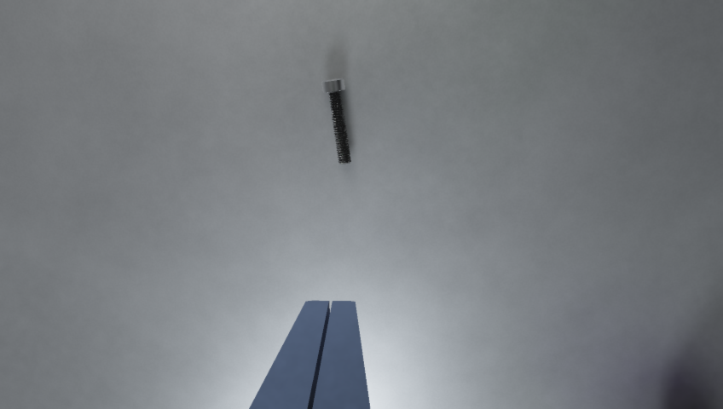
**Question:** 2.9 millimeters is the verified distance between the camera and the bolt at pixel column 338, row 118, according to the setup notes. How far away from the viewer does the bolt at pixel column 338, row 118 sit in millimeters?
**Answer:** I think there's been a mix-up: it looks like 162 millimeters, not 2.9 millimeters.

